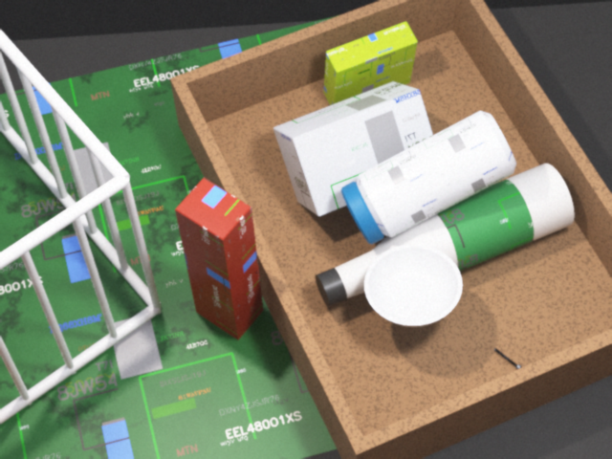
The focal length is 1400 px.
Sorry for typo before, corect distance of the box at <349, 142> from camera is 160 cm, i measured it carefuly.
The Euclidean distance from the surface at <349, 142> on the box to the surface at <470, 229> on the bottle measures 17 cm.
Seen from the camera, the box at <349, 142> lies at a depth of 160 cm.
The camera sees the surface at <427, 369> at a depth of 157.6 cm.
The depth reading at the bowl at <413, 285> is 156.3 cm.
